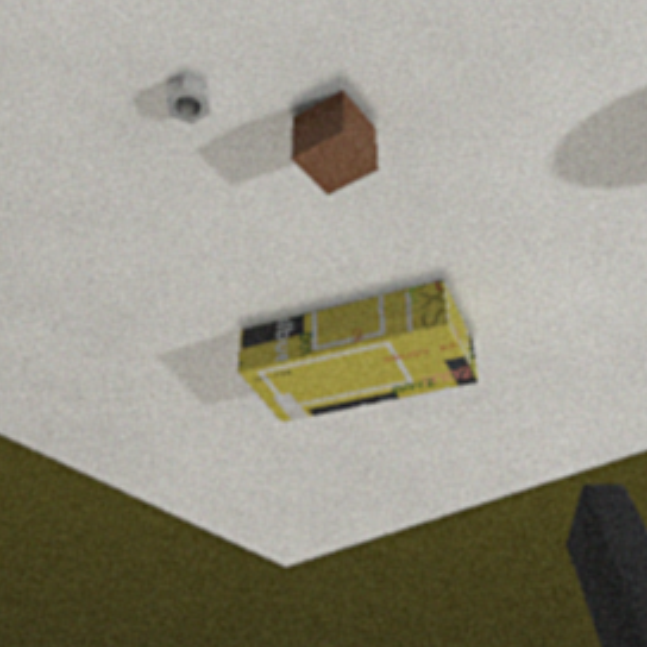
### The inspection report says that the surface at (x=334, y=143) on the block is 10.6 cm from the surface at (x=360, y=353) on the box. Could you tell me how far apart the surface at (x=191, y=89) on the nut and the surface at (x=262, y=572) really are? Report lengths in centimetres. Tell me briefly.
Straight line: 227.9 cm.

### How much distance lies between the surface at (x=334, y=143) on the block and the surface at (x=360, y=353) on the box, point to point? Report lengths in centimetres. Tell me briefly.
10.6 cm

